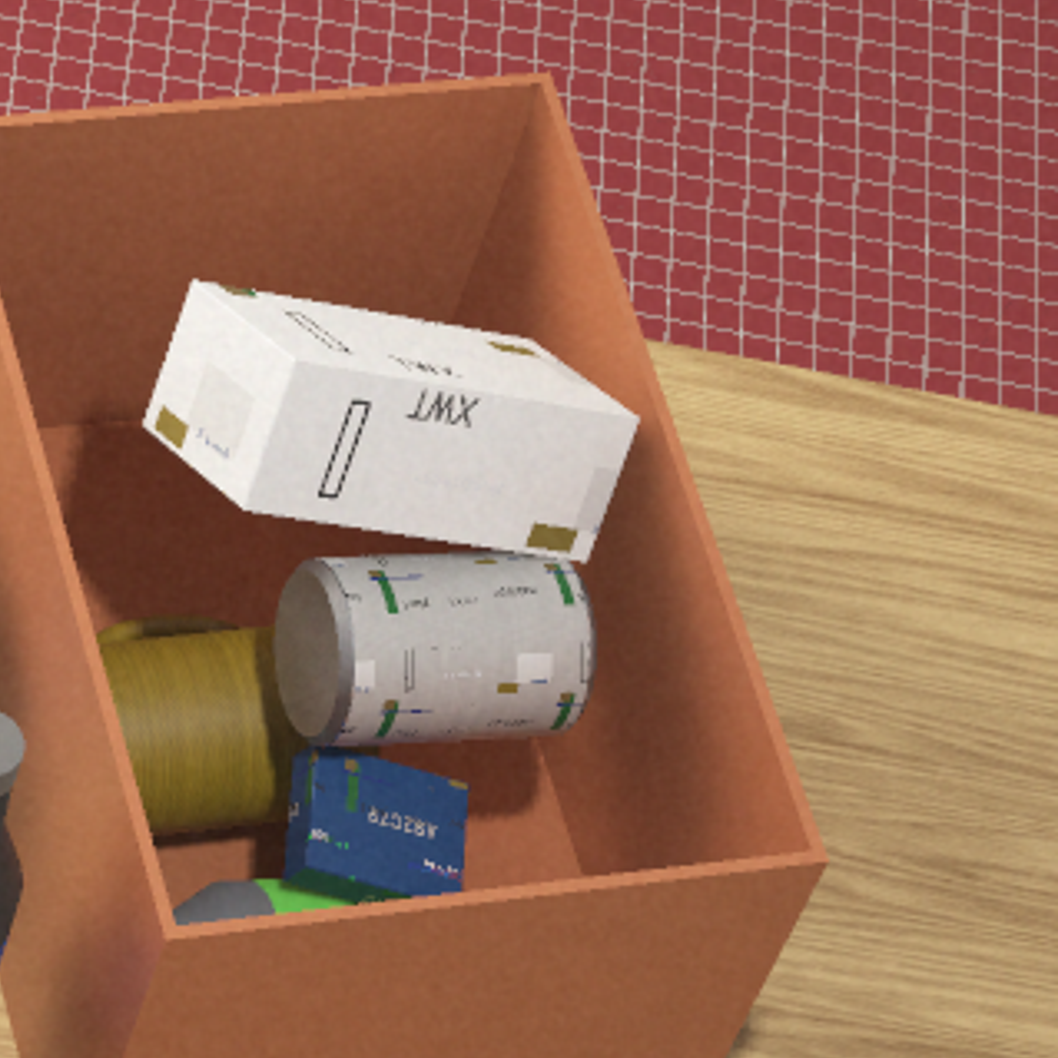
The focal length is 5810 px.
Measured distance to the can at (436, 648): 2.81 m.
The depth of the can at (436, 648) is 2.81 m.
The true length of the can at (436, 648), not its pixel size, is 0.16 m.
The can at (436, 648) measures 0.09 m across.
